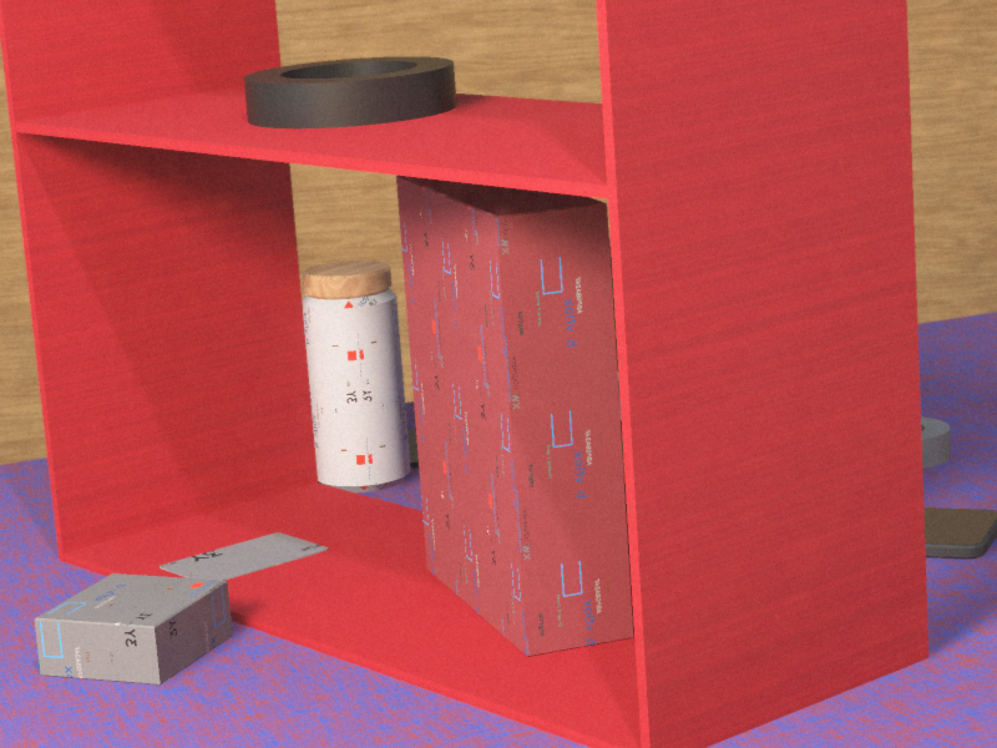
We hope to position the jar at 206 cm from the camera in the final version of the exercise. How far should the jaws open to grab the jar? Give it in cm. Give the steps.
Distance from the camera ~ 165.1 cm
Edge pixels: (309, 380), (401, 372)
Apparent span = sqrt((401 - 309)**2 + (380 - 372)**2) = 92 px
Focal length ~ 2580 px
Real span = distance from the camera * apparent span / focal length = 165.1 * 92 / 2580 = 5.9 cm
